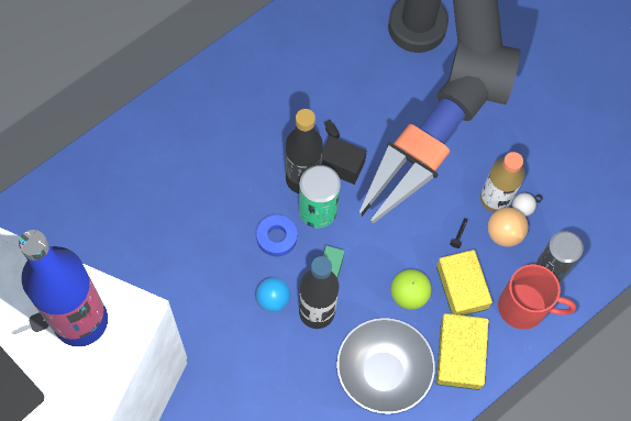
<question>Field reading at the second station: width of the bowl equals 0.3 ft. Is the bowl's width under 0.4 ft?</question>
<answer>yes</answer>
